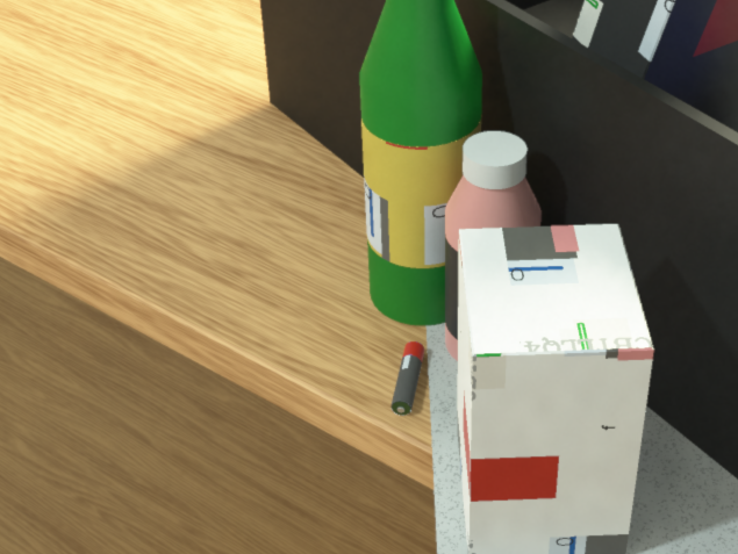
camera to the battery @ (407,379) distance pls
626 mm
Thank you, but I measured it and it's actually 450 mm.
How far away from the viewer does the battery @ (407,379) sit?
450 mm
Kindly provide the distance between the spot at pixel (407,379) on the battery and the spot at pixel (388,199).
65 mm
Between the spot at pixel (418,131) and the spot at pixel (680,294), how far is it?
103 mm
